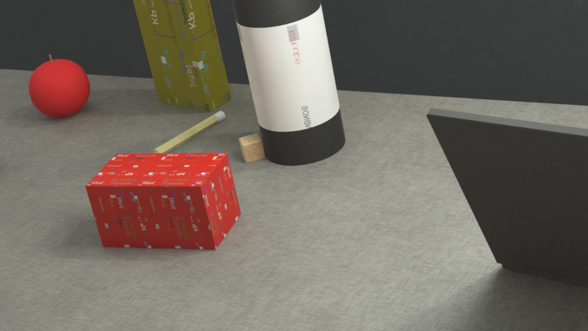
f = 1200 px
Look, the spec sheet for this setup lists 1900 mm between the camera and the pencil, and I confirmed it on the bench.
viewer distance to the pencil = 1900 mm
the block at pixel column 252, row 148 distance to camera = 1783 mm
